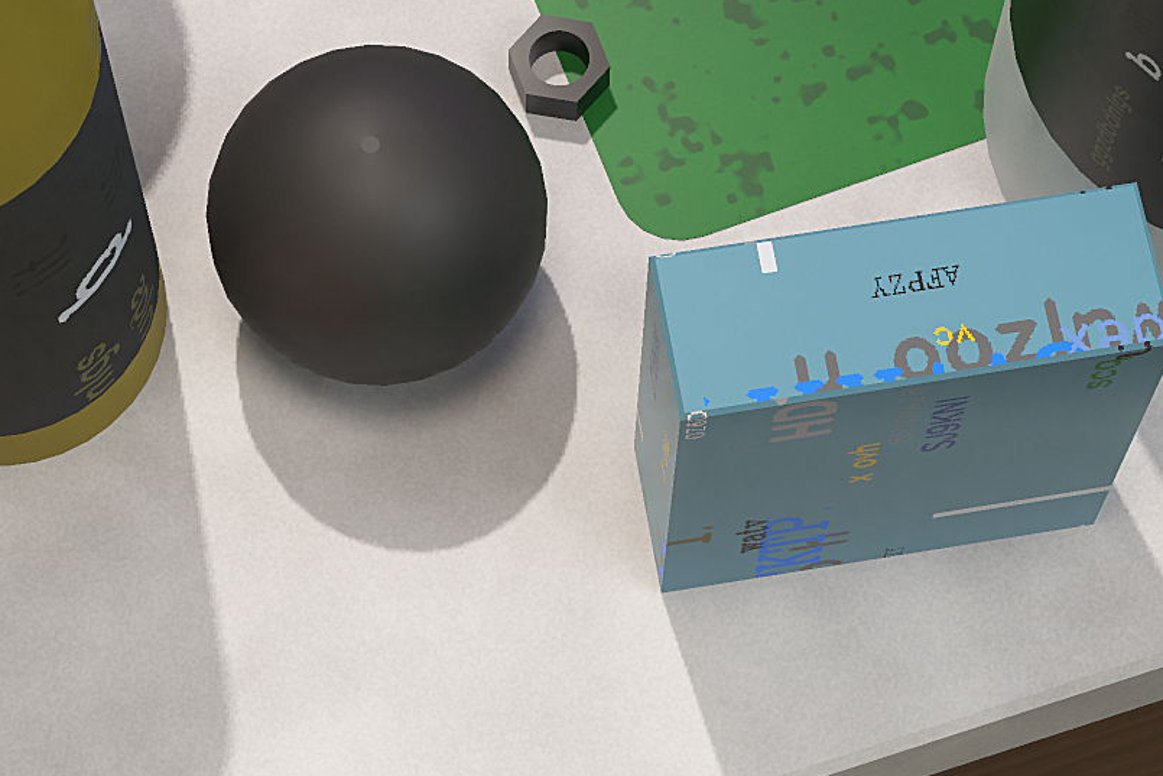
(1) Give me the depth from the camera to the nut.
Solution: approx. 25.5 in
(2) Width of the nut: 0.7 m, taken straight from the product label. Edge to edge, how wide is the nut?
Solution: 0.7 m can't be right. It looks like about 0.7 in.
